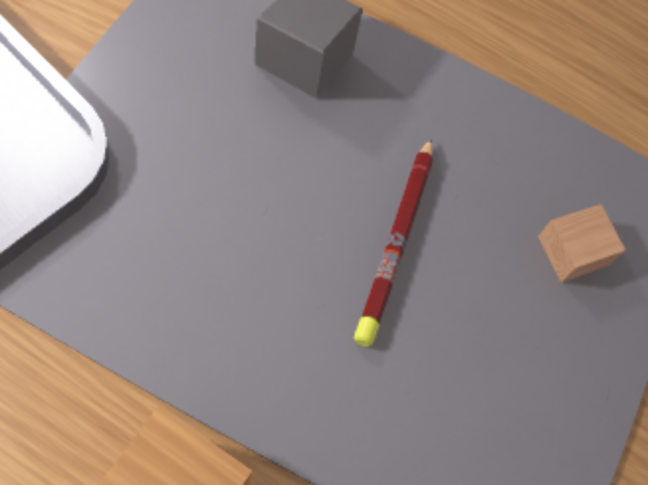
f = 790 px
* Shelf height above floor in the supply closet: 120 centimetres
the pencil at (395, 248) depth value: 31.4 centimetres
